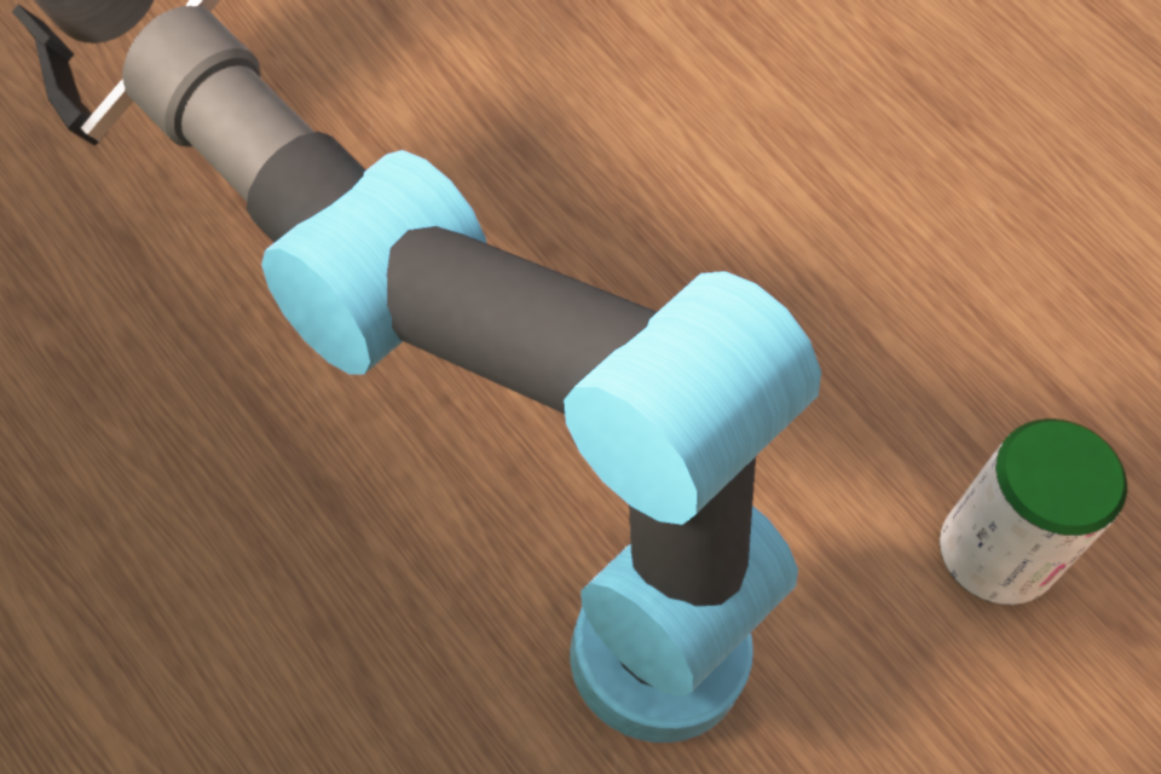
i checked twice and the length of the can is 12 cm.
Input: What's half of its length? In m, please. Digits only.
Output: 0.06
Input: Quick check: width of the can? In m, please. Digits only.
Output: 0.071
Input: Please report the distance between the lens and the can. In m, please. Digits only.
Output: 0.903
